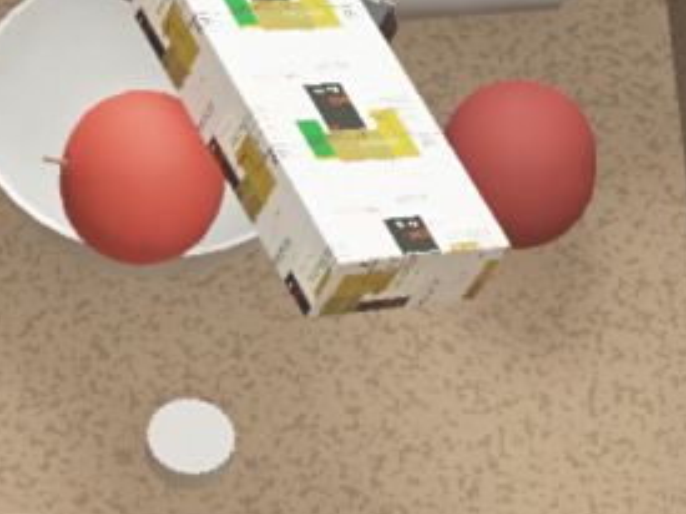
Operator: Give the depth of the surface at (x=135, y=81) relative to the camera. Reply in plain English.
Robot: Along the camera's viewing axis, the surface at (x=135, y=81) is 1.62 m out.
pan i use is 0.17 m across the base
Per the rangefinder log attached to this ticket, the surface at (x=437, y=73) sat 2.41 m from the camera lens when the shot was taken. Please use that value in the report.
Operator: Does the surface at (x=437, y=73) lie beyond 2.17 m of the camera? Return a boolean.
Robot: true
